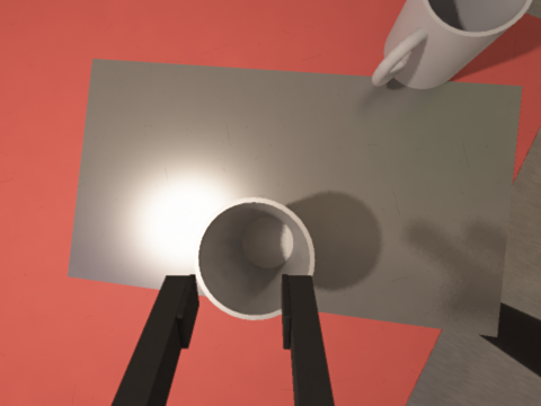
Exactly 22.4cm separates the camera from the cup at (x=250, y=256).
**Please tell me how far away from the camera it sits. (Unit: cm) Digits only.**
22.4

